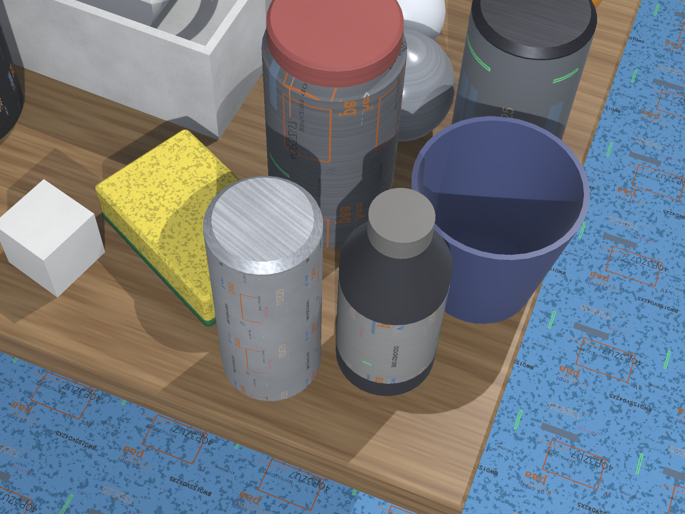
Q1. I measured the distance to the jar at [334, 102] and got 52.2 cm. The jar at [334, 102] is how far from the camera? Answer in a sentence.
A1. You said it's 52.2 cm.

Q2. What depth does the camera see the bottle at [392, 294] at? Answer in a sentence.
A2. The depth is 50.5 cm.

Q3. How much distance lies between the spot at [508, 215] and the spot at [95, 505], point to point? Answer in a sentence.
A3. It comes to 98.5 cm.

